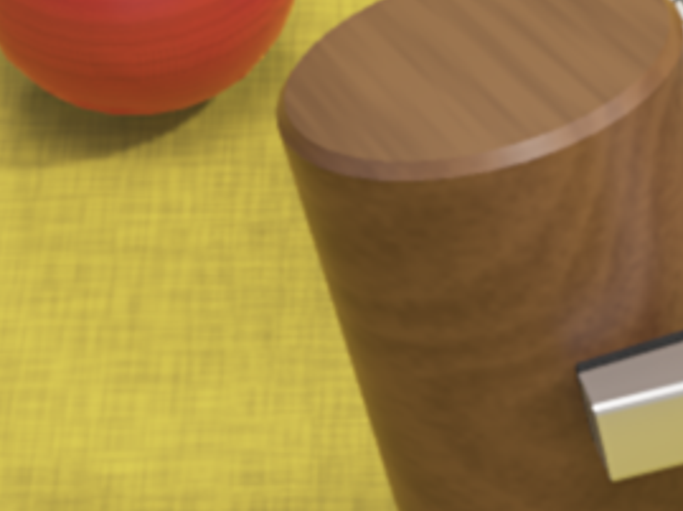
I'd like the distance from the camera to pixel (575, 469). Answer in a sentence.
The camera is separated from pixel (575, 469) by 0.243 meters.
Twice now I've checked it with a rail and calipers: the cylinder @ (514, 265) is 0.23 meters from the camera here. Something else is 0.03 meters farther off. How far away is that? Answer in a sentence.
Going by the figure you gave, it's 0.26 meters.
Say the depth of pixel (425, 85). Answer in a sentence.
The z-distance from the camera to pixel (425, 85) is 0.239 meters.
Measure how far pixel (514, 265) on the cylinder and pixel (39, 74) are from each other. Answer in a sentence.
Pixel (514, 265) on the cylinder and pixel (39, 74) are 0.246 meters apart.
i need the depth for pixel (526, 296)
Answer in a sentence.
The distance from the camera to pixel (526, 296) is 0.232 meters.
